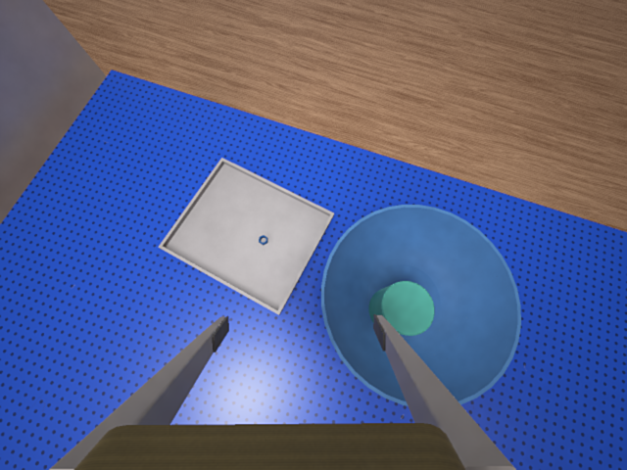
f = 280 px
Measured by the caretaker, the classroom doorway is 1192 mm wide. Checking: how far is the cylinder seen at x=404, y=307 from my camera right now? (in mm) About 248 mm
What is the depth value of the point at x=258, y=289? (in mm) About 311 mm
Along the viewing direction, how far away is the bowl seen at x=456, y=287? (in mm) About 307 mm
